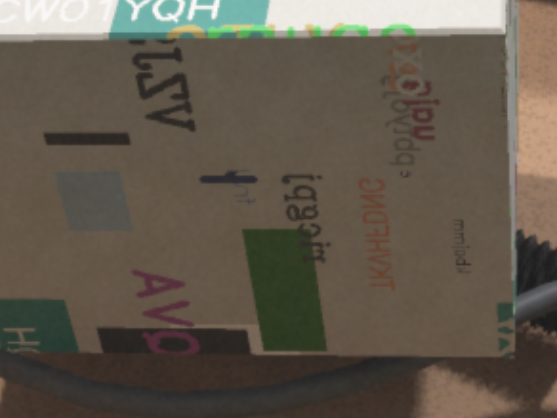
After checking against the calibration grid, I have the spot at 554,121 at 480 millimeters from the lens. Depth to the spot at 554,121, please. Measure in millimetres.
480 millimeters
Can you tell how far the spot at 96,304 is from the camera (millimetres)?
371 millimeters
